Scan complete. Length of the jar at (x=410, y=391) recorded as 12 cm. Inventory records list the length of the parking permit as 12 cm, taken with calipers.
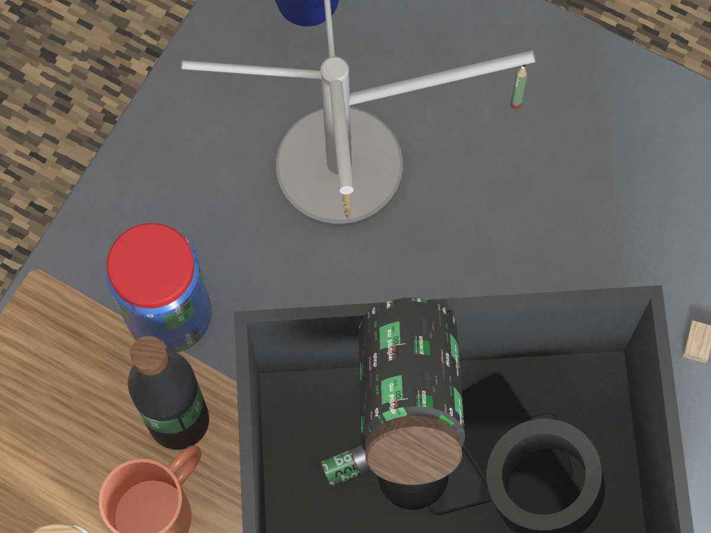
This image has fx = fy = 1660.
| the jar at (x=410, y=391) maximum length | 12 cm. |
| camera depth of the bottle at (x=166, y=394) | 108 cm. |
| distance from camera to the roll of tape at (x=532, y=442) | 115 cm. |
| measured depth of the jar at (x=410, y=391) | 102 cm. |
